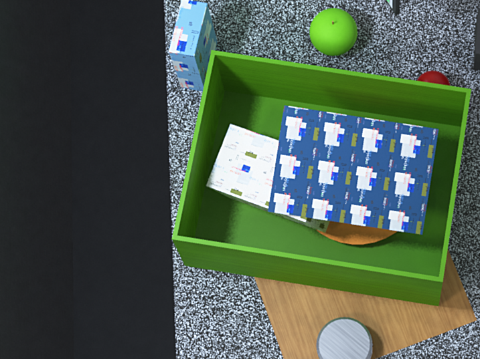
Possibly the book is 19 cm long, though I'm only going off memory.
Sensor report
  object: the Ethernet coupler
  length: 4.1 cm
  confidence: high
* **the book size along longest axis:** 23 cm.
